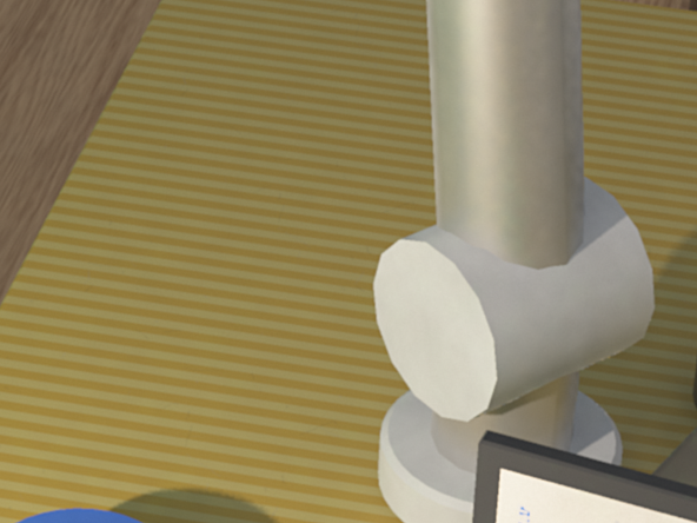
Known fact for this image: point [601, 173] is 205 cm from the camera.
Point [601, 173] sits 205 cm from the camera.
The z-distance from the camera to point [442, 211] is 166.4 cm.
